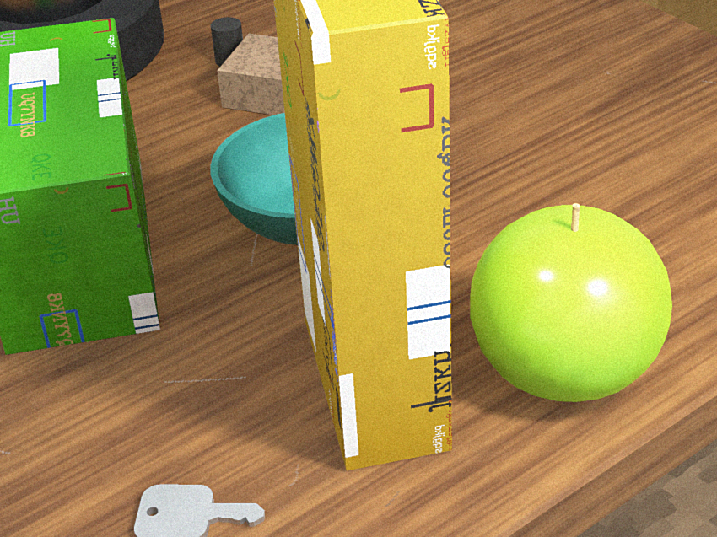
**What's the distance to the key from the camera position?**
It's about 447 mm away.

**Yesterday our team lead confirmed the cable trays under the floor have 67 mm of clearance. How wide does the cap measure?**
Somewhere near 15 mm.

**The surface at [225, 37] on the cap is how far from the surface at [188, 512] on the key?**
They're about 304 mm apart.

